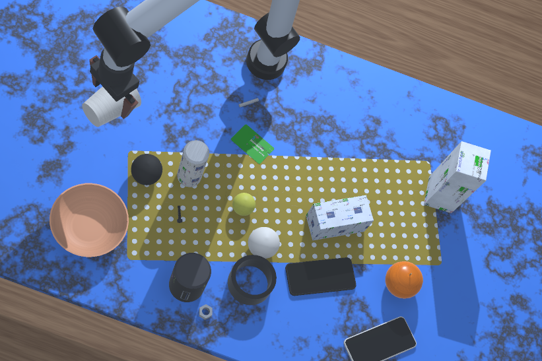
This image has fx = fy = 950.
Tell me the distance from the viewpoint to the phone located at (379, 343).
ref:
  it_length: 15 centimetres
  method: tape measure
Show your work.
Real size = 15.0 cm (as stated)
Edge pixels: (349, 356), (410, 330)
Apparent size = √((410 − 349)² + (356 − 330)²) = 66 px
Distance from the camera = focal length × real size / apparent size = 950 × 15.0 / 66 = 215.9 cm
